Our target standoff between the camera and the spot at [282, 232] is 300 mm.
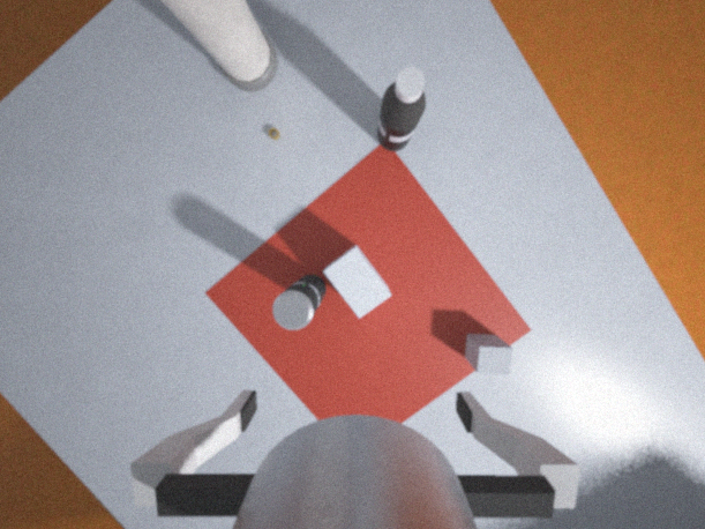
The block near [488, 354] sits 429 mm from the camera.
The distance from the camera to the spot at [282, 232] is 471 mm.
